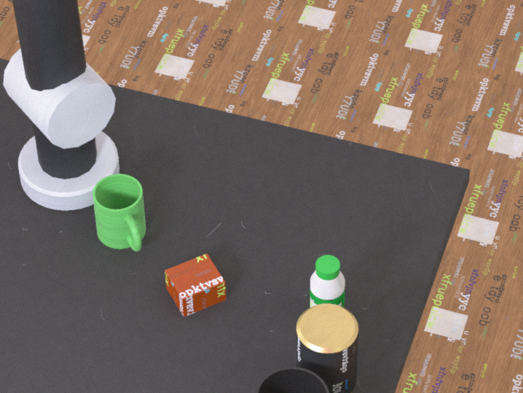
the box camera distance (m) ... 2.29
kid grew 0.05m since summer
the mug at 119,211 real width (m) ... 0.06
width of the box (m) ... 0.07
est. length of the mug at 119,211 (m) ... 0.1
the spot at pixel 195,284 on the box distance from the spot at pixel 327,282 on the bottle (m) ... 0.18
